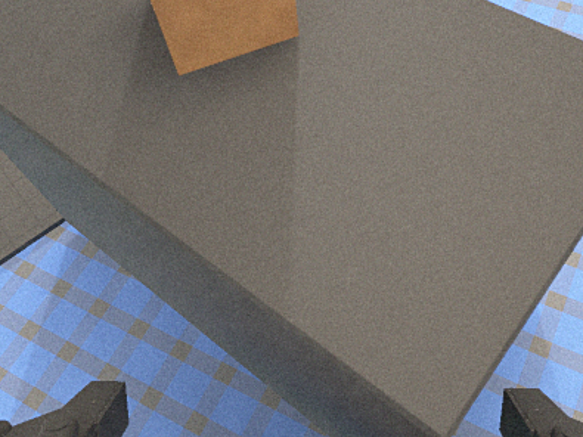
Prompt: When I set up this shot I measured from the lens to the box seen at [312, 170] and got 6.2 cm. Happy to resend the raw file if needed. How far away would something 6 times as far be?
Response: 37.2 cm

